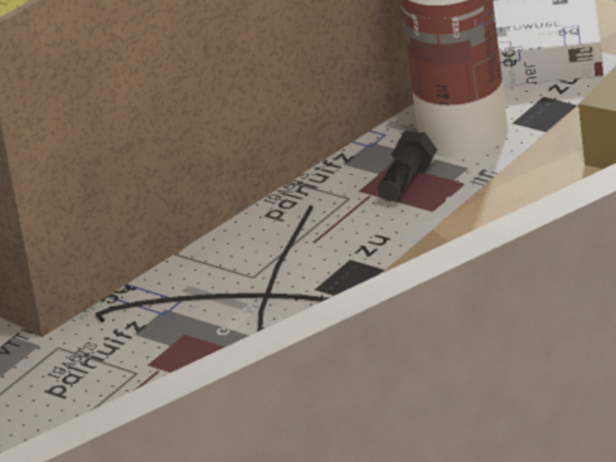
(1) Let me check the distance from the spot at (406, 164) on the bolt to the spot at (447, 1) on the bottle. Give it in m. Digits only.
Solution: 0.11
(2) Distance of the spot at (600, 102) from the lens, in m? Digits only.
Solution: 2.41
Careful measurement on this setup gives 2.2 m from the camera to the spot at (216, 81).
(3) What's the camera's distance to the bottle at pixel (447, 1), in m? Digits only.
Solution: 2.22
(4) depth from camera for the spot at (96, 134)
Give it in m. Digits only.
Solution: 2.14
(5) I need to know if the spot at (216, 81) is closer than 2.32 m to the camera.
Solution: yes
